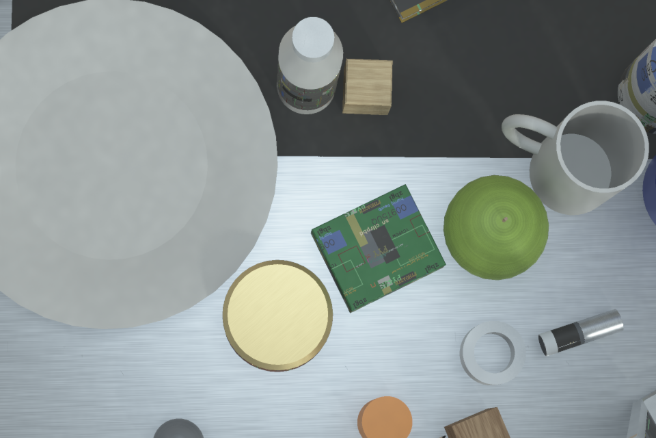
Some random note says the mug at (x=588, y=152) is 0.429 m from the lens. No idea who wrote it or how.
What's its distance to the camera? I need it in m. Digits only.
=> 1.227
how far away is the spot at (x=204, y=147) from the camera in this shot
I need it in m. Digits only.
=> 1.213
